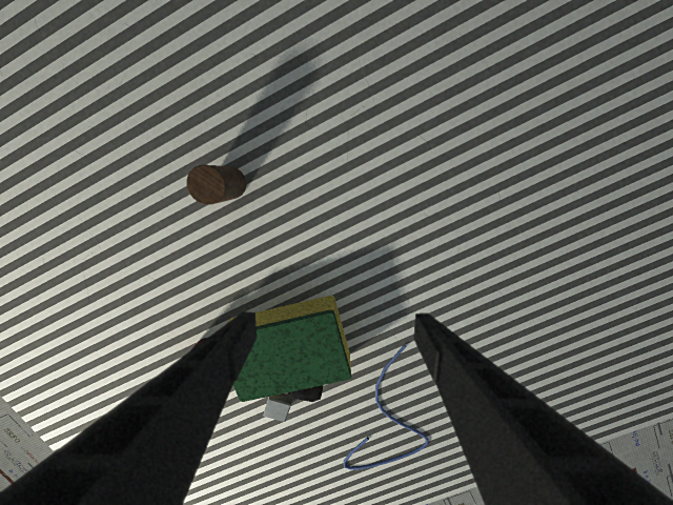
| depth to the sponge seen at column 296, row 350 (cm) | 25.1 |
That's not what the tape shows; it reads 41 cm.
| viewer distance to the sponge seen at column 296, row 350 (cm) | 41 |
